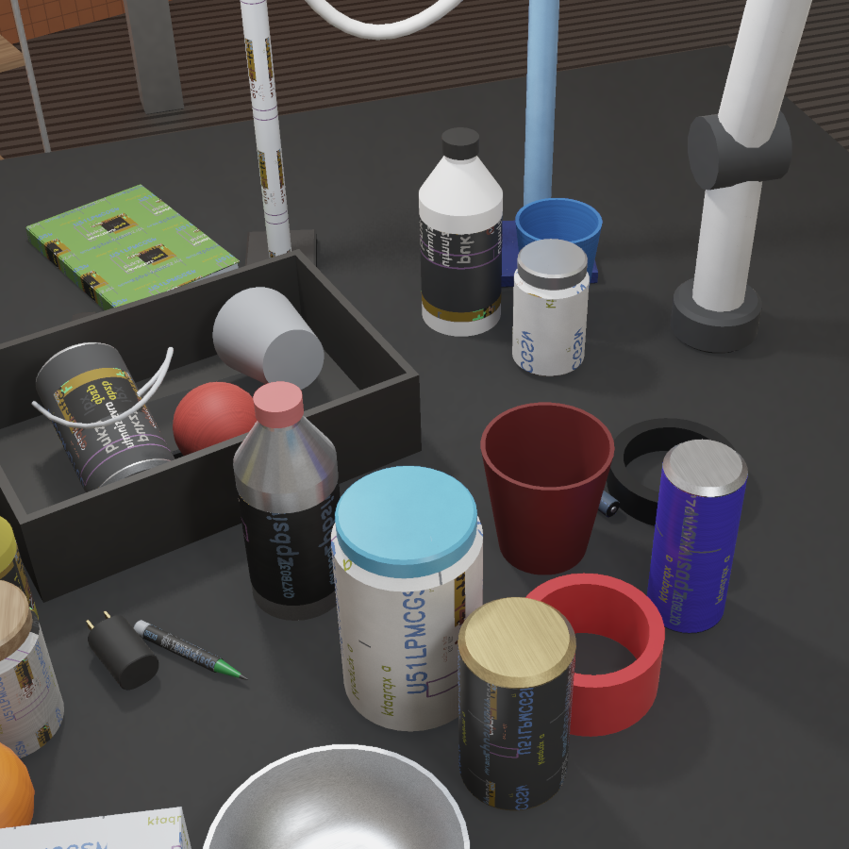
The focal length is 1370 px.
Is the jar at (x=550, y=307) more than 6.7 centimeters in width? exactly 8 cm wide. Yes.
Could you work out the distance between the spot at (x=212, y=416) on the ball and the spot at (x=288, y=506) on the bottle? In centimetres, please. 22
